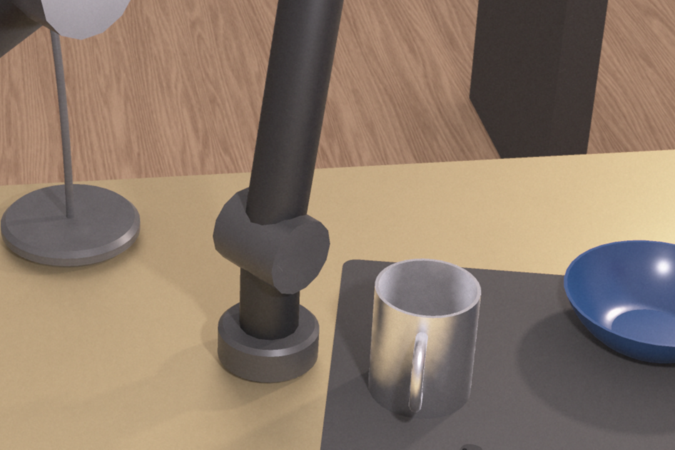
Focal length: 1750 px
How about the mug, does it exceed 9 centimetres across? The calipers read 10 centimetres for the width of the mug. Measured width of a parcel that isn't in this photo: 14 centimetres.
yes
